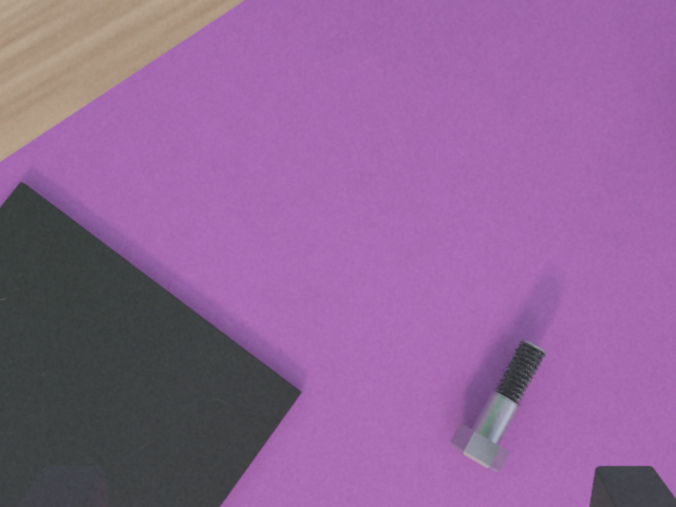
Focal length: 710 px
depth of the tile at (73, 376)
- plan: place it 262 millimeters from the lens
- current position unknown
Approximately 199 millimeters.

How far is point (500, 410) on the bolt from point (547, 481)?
Approximately 24 millimeters.

